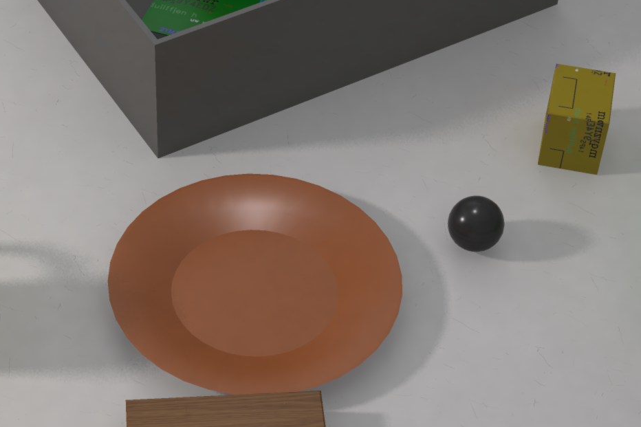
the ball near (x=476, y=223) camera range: 1.26 m
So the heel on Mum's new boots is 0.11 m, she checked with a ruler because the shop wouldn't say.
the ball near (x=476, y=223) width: 0.04 m
